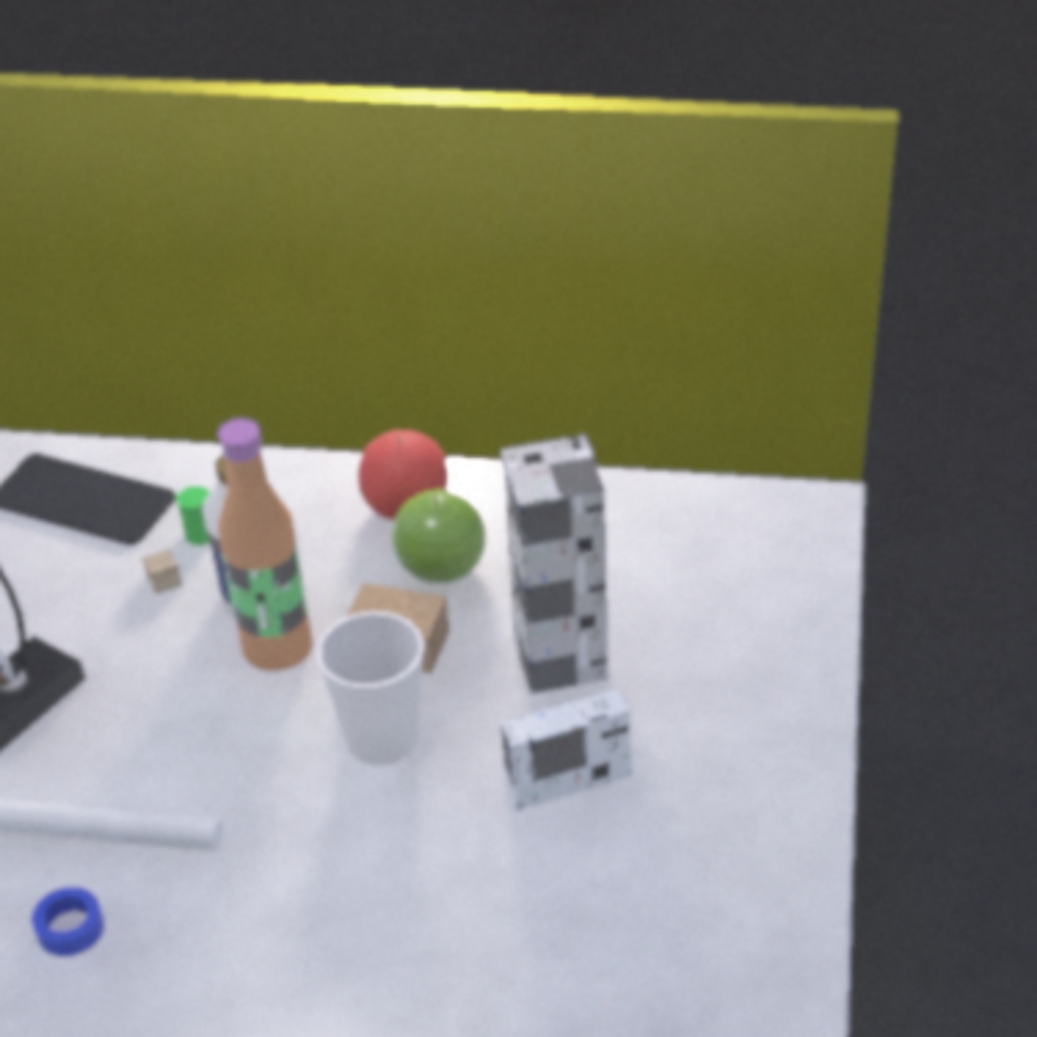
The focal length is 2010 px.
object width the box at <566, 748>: 0.1 m.
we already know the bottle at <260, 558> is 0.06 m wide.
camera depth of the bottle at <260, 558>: 1.63 m.
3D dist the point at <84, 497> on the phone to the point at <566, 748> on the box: 0.59 m.
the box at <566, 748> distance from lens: 1.58 m.
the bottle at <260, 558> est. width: 0.06 m.
